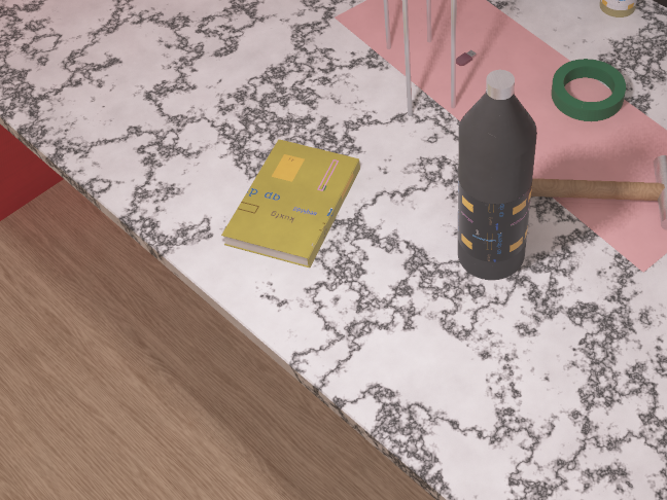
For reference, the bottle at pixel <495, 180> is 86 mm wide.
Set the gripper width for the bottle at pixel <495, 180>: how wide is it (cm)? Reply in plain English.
Based on your figure, 8.6 centimetres.
